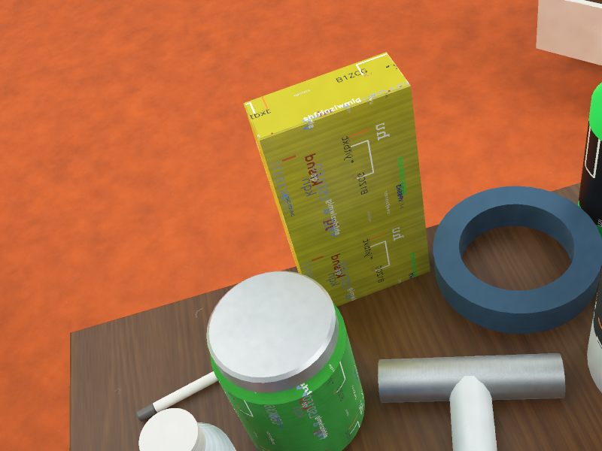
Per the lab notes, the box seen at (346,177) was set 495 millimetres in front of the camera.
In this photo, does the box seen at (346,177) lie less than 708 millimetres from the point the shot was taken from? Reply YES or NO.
YES
